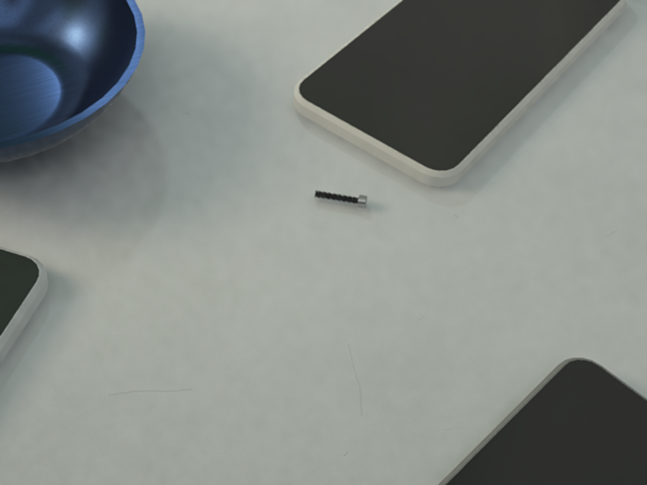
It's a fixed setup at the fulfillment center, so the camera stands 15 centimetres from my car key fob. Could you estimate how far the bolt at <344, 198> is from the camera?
37.9 centimetres
